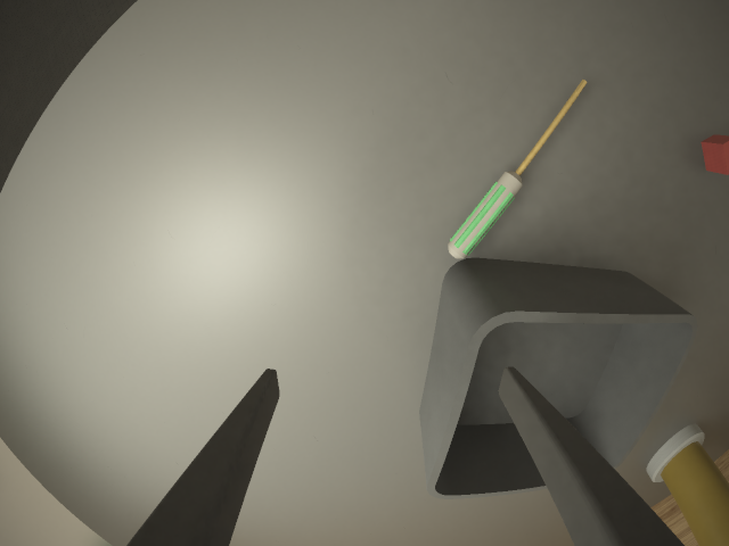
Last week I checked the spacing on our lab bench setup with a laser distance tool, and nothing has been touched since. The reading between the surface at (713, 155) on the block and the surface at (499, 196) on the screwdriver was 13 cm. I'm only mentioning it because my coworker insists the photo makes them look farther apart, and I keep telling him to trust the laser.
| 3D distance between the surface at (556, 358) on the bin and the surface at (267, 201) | 14.7 cm. |
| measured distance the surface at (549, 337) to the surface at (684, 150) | 11.8 cm. |
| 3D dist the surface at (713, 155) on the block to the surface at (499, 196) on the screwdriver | 13 cm. |
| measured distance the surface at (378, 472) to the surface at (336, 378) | 7.9 cm. |
